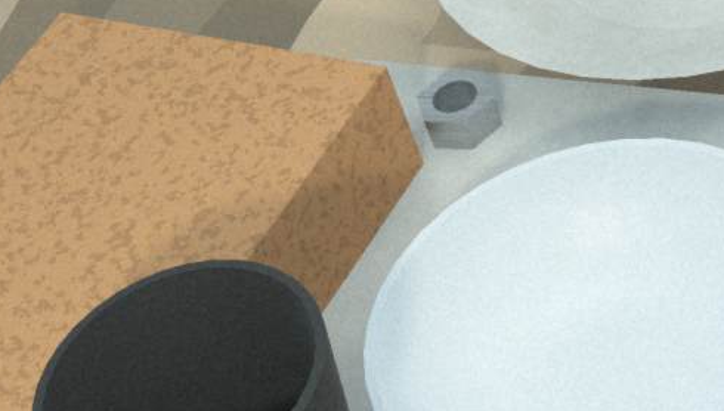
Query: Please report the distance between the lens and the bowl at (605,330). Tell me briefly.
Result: Around 67.9 cm.
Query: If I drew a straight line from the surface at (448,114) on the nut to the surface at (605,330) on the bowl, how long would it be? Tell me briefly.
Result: approx 11.6 cm
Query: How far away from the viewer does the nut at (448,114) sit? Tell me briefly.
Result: The nut at (448,114) sits about 75.9 cm away.
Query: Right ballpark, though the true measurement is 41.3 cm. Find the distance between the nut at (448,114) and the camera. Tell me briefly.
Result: The stated value is 41.3 cm.
